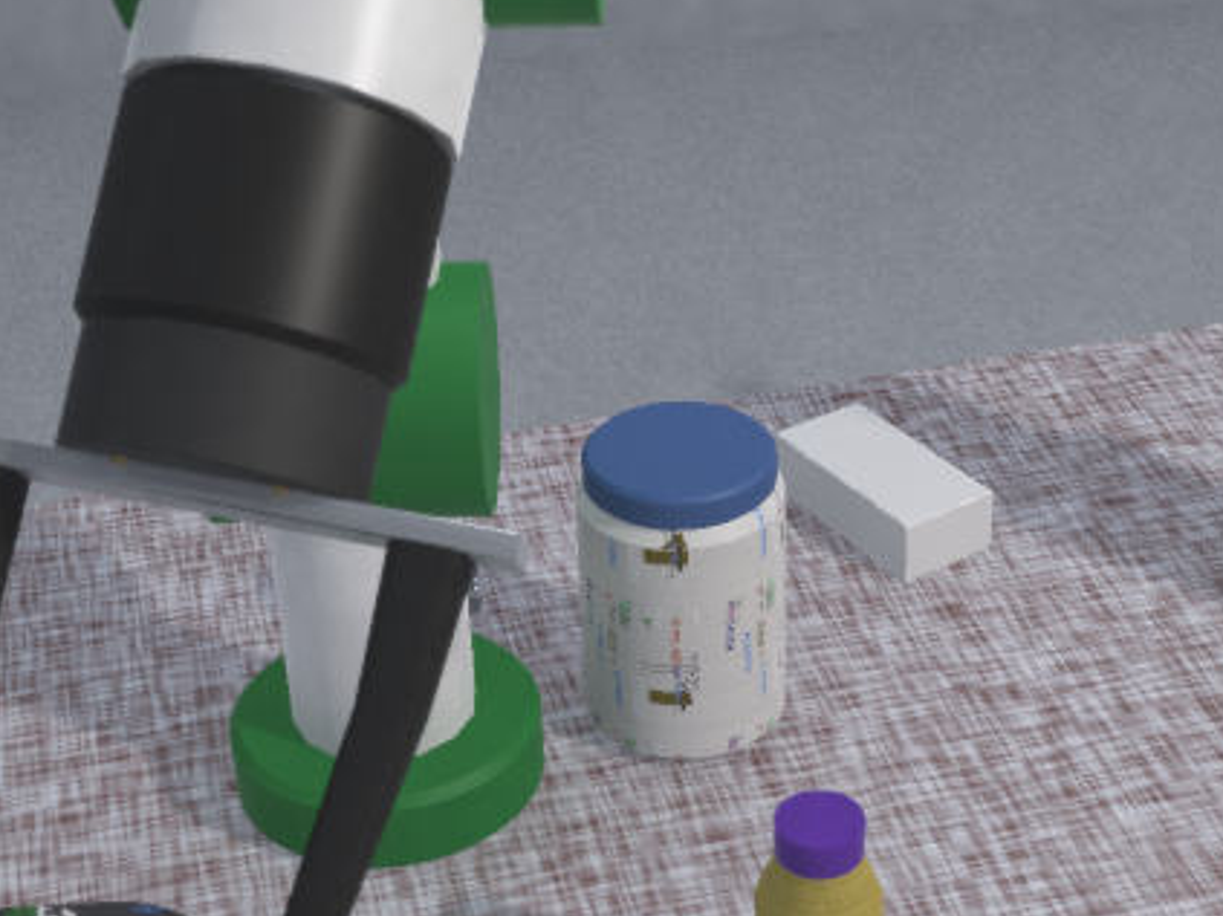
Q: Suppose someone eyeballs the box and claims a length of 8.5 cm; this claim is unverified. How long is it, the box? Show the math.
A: Depth ≈ 114.2 cm
Opposite edges: (786, 429), (972, 552)
Size in the image = sqrt((972 - 786)^2 + (552 - 429)^2) = 223 px
Focal length ≈ 2490 px
Physical size = depth * size in the image / focal length = 114.2 * 223 / 2490 = 10.2 cm
